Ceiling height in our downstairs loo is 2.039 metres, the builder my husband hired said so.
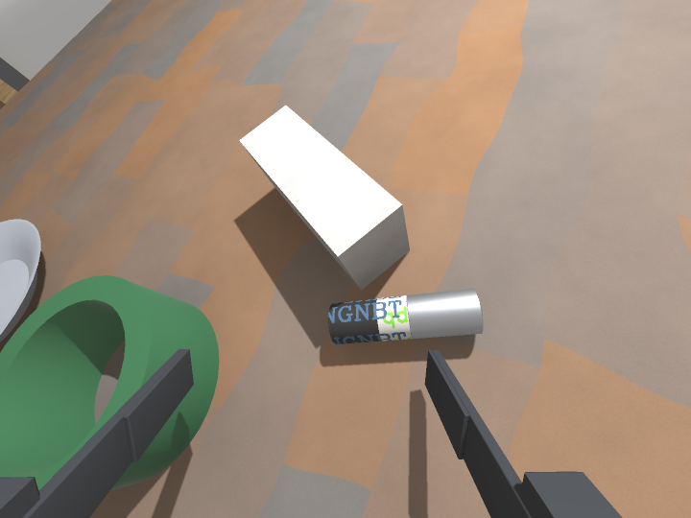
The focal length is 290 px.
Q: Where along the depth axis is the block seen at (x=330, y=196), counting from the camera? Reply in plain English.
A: Maybe 0.14 metres.
